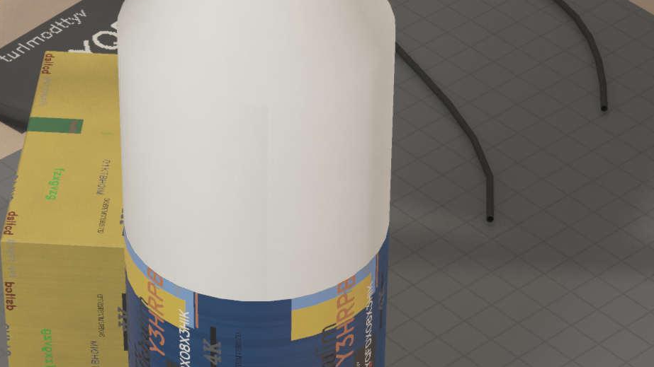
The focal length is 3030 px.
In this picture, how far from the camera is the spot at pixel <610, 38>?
About 136 centimeters
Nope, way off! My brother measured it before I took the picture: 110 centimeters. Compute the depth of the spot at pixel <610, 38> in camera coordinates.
110 centimeters
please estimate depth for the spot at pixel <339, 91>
About 75.2 centimeters
